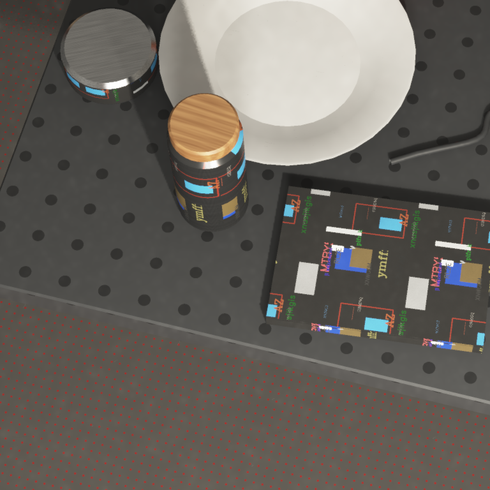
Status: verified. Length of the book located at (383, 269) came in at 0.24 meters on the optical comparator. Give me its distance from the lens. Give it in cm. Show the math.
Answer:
Actual size ~ 24.0 cm (as stated)
Opposite edges: (277, 254), (489, 283)
Size in the image = sqrt((489 - 277)**2 + (283 - 254)**2) = 214 px
Focal length ~ 1630 px
Distance = focal length * actual size / size in the image = 1630 * 24.0 / 214 = 182.8 cm
